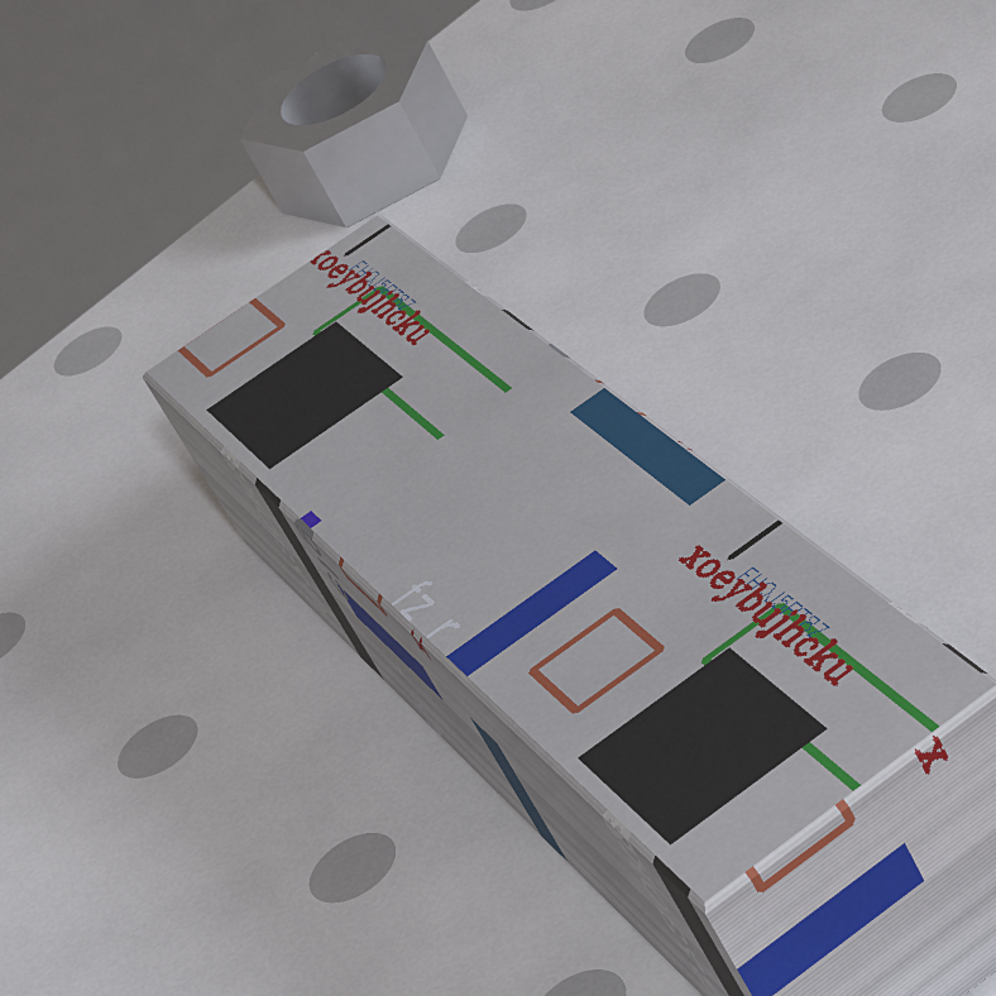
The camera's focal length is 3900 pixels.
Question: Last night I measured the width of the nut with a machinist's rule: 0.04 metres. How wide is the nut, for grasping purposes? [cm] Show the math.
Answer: Actual span = 4.0 cm (your figure)
There's nothing to calculate: the width is 4.0 cm.
